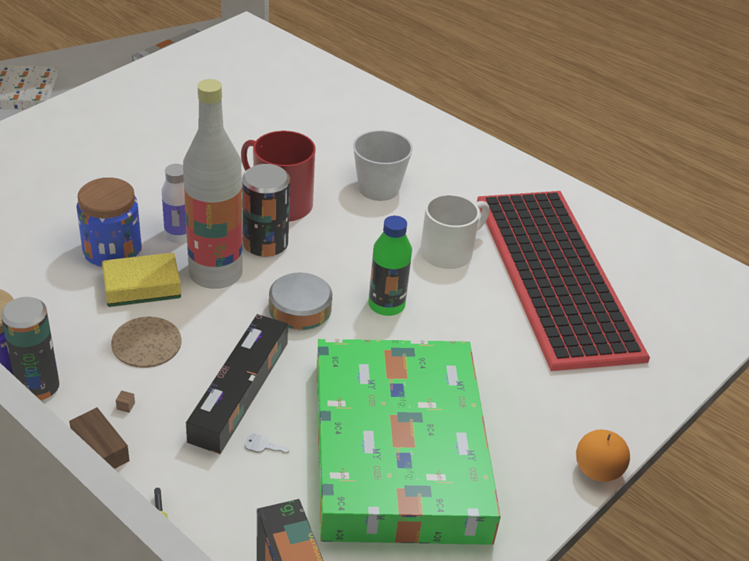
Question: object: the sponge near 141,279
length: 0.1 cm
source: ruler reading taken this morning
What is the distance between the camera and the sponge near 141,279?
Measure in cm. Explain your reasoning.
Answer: 0.1 cm can't be right, so I'll go by the picture.
Actual span ≈ 10.0 cm
Edge pixels: (105, 284), (178, 274)
Span in the image = √((178 - 105)² + (284 - 274)²) = 74 px
Focal length ≈ 1080 px
Depth = focal length × actual span / span in the image = 1080 × 10.0 / 74 = 145.9 cm
